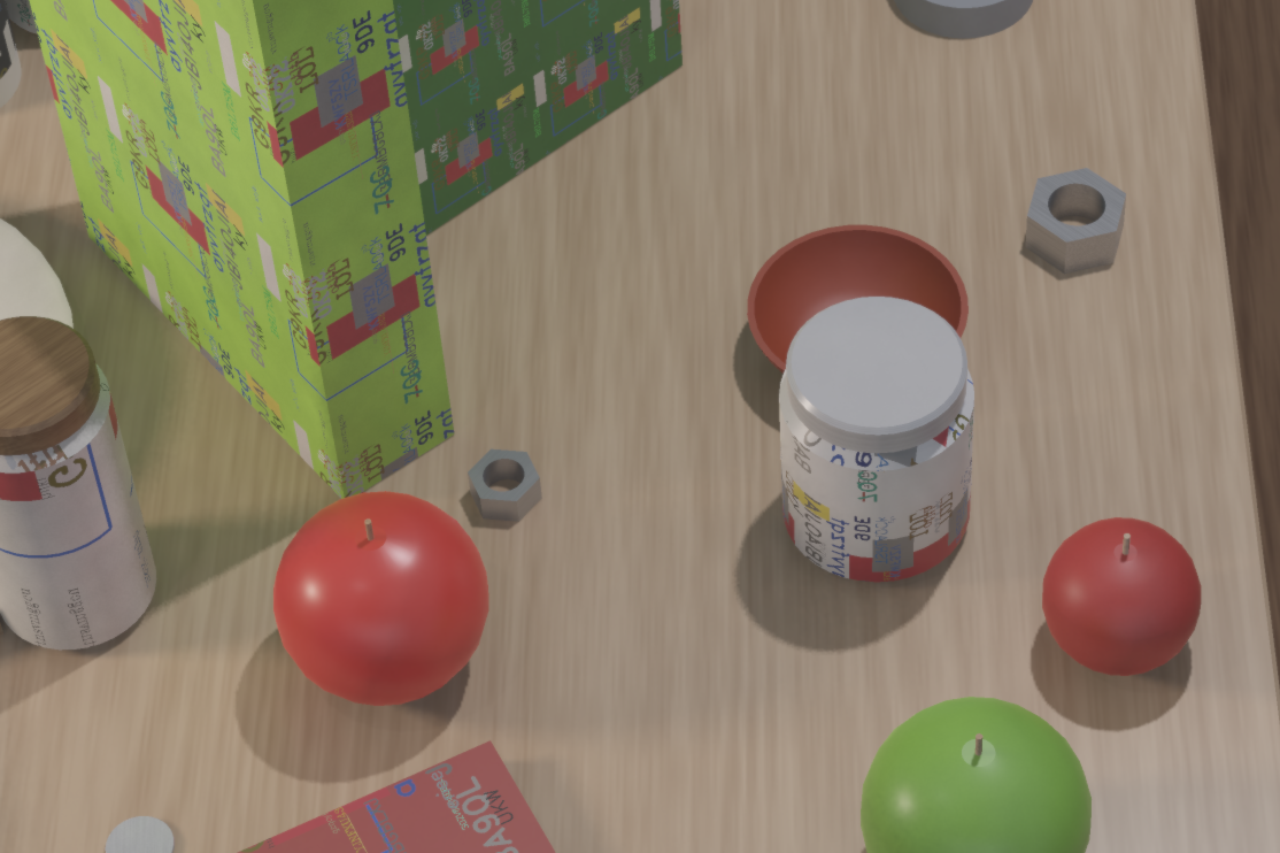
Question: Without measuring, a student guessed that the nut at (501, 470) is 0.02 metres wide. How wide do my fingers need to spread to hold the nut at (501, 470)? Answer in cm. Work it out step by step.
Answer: Distance ≈ 141.6 cm
Edge pixels: (474, 500), (535, 470)
Span in the image = √((535 - 474)² + (500 - 470)²) = 68 px
Focal length ≈ 3520 px
True span = distance × span in the image / focal length = 141.6 × 68 / 3520 = 2.7 cm
